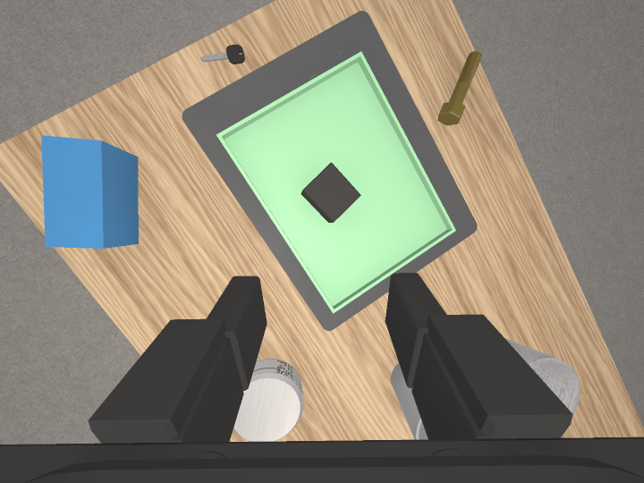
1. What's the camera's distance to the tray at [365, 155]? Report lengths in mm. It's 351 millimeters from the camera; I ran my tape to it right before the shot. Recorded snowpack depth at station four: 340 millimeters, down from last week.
351 millimeters.
